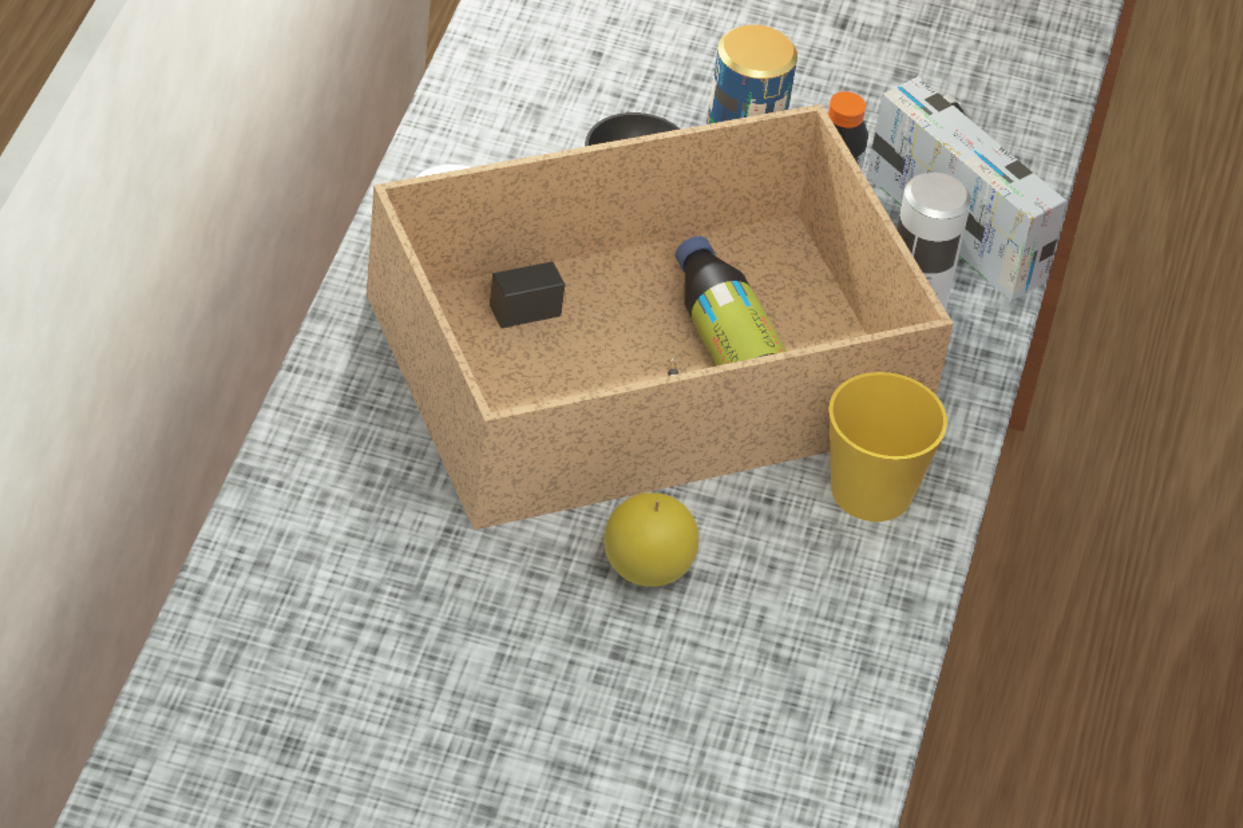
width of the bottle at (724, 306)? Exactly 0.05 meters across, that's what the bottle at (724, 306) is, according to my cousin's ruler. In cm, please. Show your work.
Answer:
Actual span = 5.0 cm (from the question)
No estimate is needed, so the answer is 5.0 cm.
